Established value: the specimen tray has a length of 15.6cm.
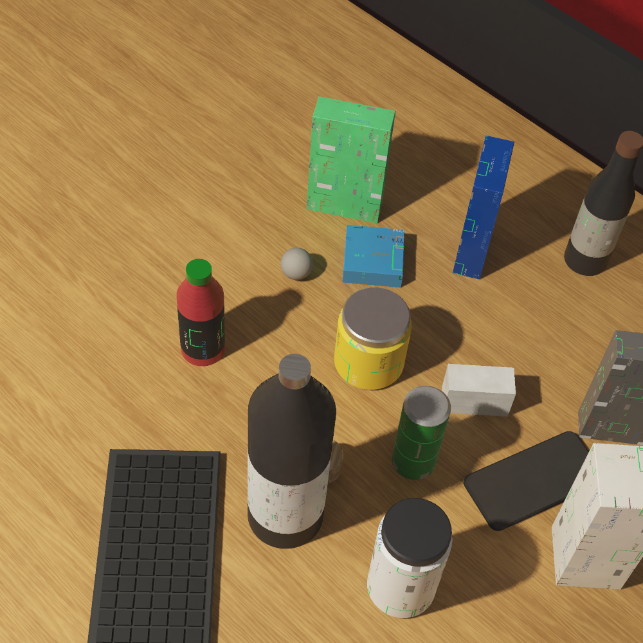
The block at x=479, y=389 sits 138.1cm from the camera.
